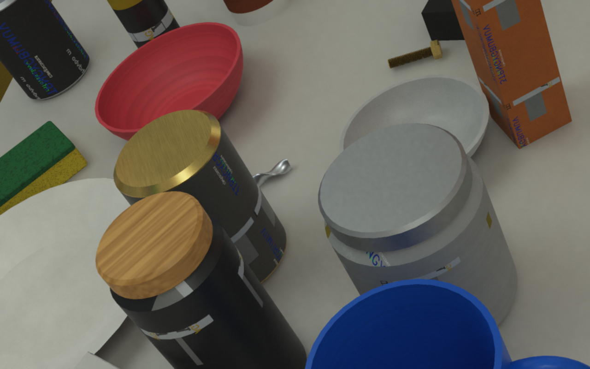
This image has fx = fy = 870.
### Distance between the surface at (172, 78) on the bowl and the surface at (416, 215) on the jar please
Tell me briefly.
I get 0.415 m.

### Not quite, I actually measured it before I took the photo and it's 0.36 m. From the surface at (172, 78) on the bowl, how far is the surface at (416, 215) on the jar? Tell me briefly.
That's given as 0.36 m.

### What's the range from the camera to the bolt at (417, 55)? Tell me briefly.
The camera is 0.582 m from the bolt at (417, 55).

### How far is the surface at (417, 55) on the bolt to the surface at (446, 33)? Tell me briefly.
It comes to 0.026 m.

